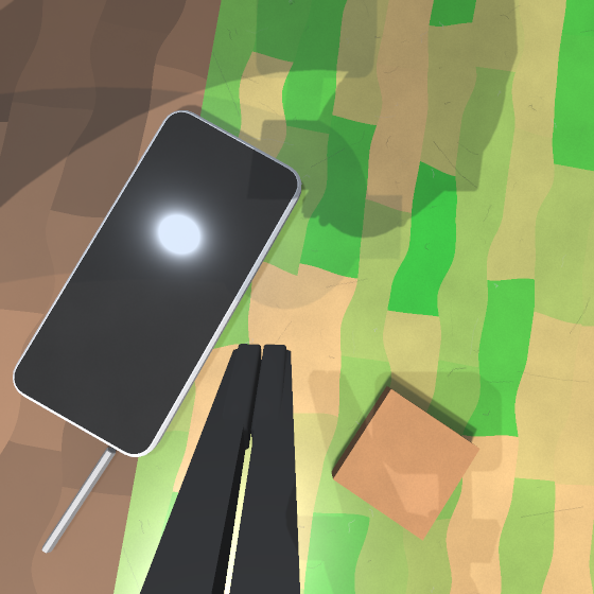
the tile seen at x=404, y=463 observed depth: 16.2cm
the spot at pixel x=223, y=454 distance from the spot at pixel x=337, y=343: 11cm
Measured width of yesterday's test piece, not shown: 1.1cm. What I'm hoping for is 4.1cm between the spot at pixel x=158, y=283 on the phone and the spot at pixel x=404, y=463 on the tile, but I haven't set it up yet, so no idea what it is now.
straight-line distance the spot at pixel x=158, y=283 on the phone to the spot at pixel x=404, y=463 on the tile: 14.2cm
